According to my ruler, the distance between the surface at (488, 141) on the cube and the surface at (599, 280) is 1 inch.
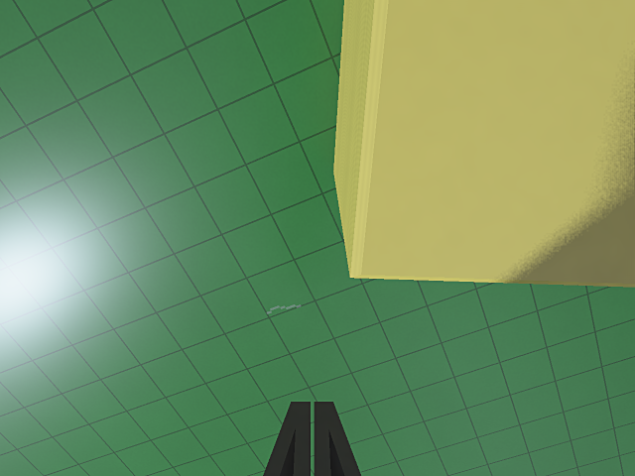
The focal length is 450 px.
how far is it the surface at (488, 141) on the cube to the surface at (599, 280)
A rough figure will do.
1 inch
